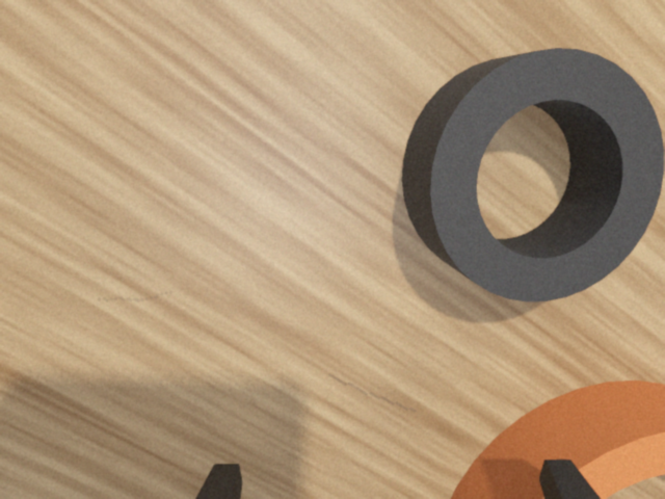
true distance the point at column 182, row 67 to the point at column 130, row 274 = 5 cm
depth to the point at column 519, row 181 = 13 cm
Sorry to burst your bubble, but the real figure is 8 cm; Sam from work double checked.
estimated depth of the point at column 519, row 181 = 8 cm
